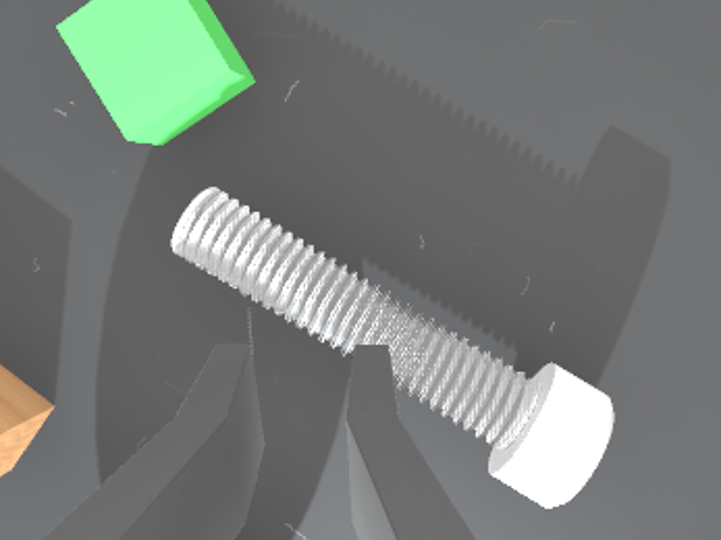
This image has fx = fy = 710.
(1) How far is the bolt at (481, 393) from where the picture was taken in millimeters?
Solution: The range from the camera to the bolt at (481, 393) is 165 mm.
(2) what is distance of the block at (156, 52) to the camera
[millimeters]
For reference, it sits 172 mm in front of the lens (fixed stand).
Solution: The distance from the camera to the block at (156, 52) is 172 mm.
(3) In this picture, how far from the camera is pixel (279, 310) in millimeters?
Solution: The depth of pixel (279, 310) is 174 mm.
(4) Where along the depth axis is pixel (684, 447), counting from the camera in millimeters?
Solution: The camera is separated from pixel (684, 447) by 180 mm.
